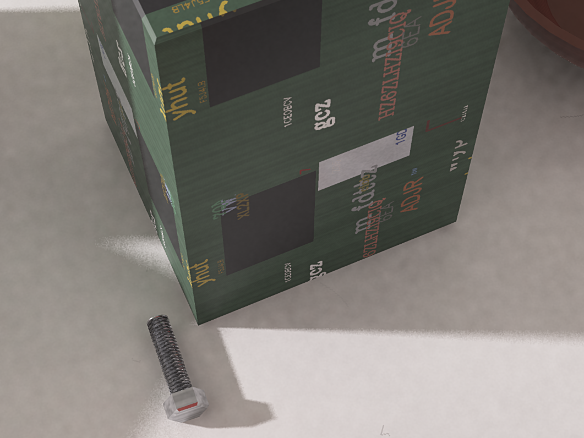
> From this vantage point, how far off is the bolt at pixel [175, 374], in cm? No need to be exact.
32 centimetres
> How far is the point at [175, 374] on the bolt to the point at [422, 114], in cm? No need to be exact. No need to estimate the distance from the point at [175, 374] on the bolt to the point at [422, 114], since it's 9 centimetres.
9 centimetres
